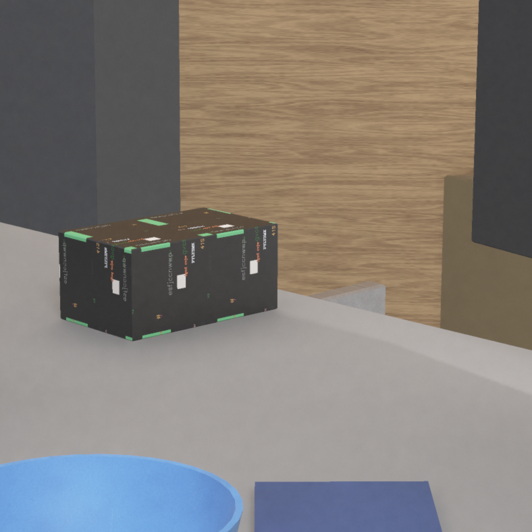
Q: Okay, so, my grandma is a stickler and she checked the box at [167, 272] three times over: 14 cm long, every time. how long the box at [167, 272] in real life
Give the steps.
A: Actual span = 14.0 cm (as stated)
No estimate is needed, so the answer is 14.0 cm.
